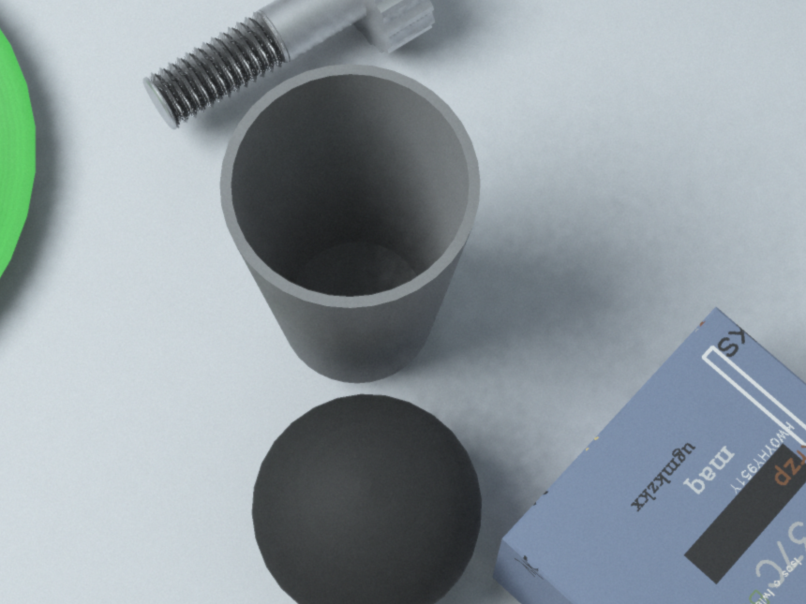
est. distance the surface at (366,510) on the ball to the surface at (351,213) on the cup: 4.3 in.
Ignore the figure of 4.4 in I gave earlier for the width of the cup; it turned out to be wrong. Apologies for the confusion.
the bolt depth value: 25.9 in.
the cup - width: 2.7 in.
